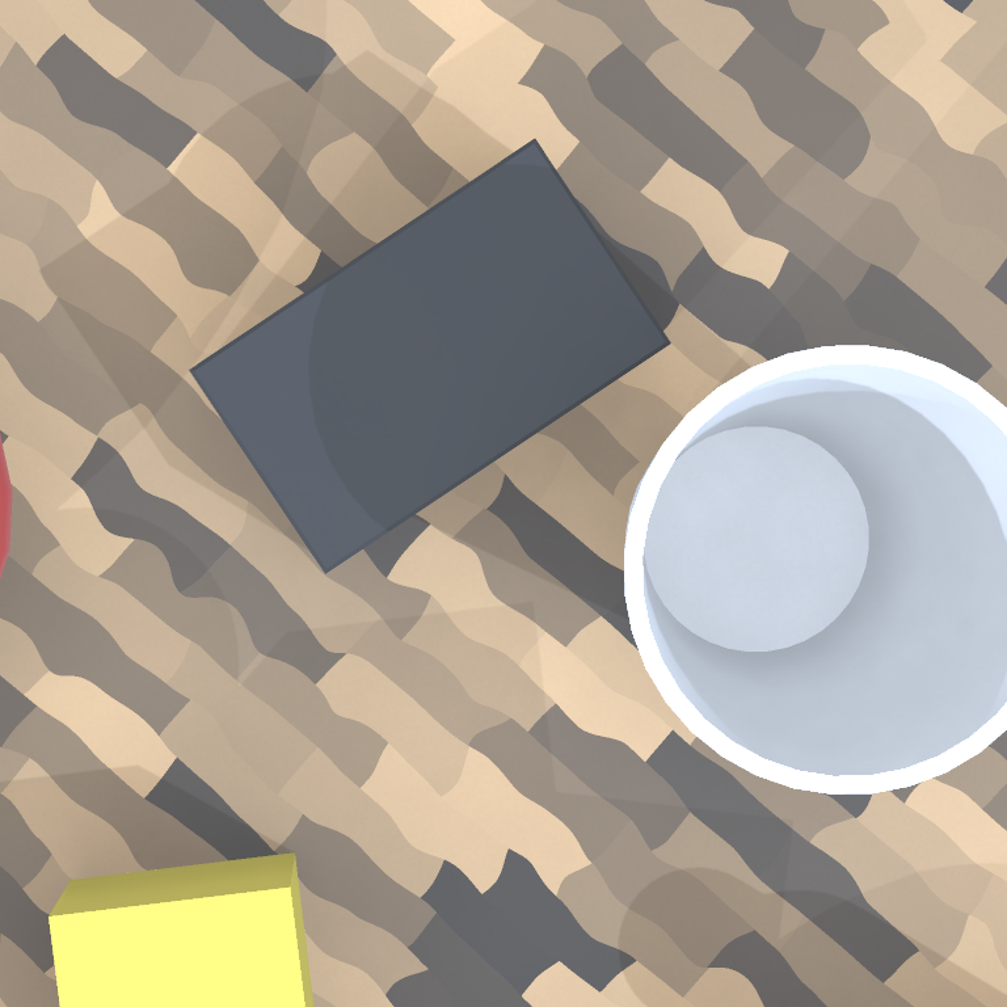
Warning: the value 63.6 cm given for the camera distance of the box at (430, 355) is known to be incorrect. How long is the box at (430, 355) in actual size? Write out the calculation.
Depth ~ 53.8 cm
Edge pixels: (257, 471), (602, 241)
Apparent span = sqrt((602 - 257)**2 + (471 - 241)**2) = 415 px
Focal length ~ 2920 px
True span = depth * apparent span / focal length = 53.8 * 415 / 2920 = 7.6 cm
